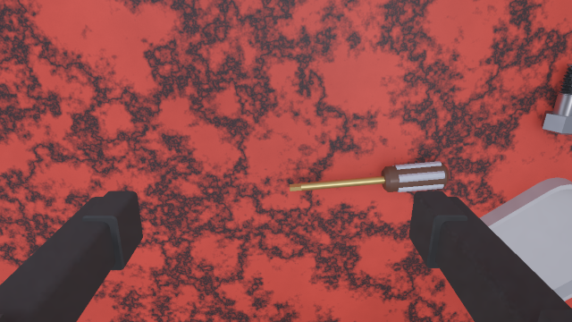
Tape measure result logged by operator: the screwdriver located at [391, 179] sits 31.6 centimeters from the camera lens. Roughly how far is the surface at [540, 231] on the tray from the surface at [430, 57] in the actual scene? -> 20.1 centimeters.
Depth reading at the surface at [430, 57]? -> 30.5 centimeters.
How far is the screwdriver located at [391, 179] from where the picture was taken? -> 31.6 centimeters.
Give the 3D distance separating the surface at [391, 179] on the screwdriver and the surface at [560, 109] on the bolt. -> 14.4 centimeters.
